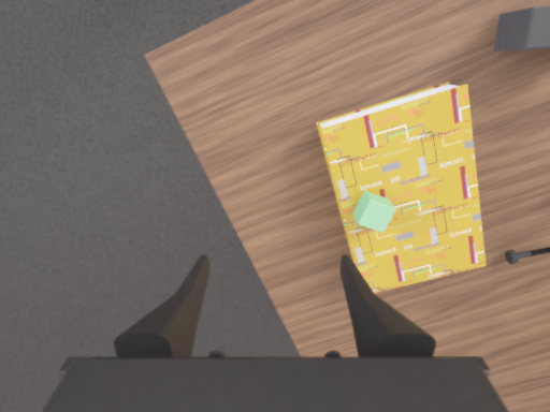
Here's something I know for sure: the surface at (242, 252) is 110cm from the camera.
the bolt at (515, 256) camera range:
27.2cm
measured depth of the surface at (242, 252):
110cm
